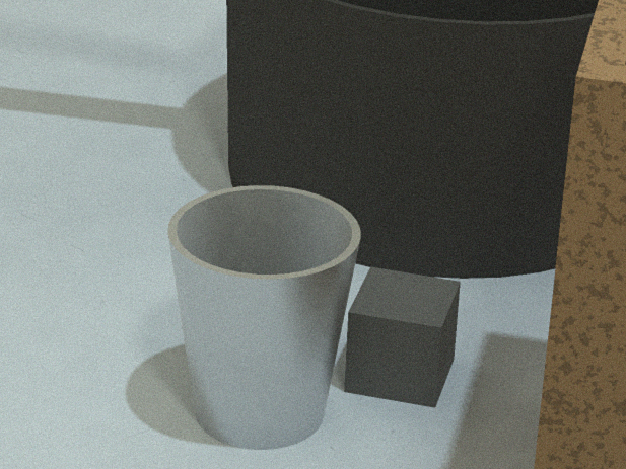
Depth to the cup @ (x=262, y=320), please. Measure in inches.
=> around 26.9 inches
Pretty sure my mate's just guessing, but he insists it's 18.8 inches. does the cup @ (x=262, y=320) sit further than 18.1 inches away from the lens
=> yep
